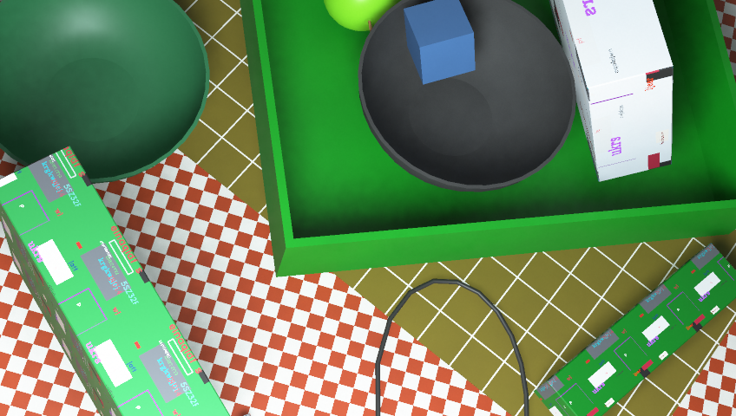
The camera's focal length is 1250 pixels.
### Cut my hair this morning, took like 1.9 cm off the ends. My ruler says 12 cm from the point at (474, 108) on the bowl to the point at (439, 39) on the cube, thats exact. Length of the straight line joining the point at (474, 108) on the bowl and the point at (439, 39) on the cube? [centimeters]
12 cm

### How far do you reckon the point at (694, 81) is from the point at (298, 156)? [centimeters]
46.2 cm

